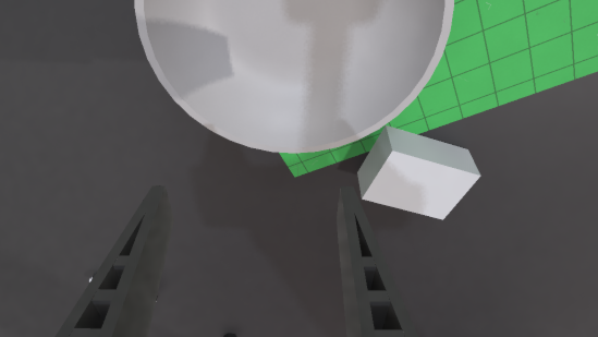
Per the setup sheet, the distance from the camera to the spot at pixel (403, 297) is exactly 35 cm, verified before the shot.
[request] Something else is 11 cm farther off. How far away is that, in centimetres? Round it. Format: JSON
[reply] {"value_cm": 46}
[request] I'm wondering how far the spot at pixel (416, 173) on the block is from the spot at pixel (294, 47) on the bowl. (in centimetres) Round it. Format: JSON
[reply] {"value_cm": 9}
